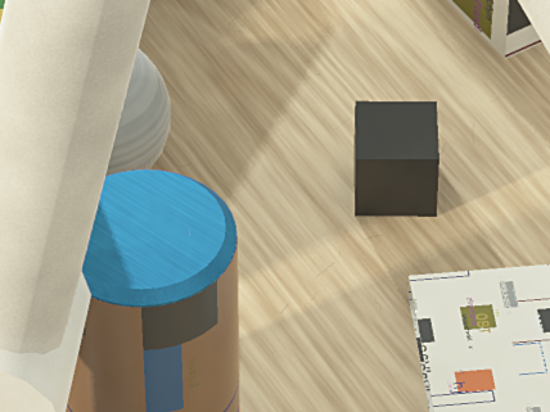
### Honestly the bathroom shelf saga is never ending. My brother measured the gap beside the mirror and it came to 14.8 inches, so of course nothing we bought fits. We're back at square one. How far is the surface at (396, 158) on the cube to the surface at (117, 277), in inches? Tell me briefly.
Looks like 7.9 inches.

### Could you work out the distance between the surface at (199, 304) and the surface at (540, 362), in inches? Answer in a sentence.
It comes to 6.8 inches.

